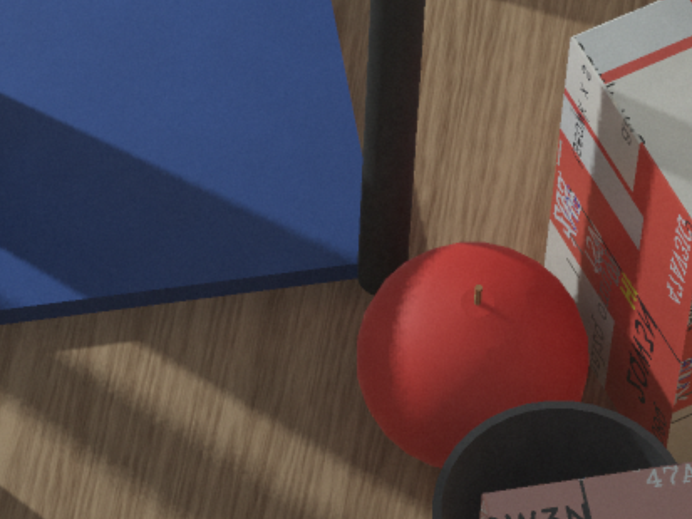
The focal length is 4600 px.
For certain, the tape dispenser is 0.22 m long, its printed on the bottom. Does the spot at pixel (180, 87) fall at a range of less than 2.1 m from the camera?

Yes

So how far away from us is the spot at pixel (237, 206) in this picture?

Seen from the camera, the spot at pixel (237, 206) lies at a depth of 1.7 m.

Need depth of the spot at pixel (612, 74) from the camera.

The spot at pixel (612, 74) has a depth from the camera of 1.6 m.

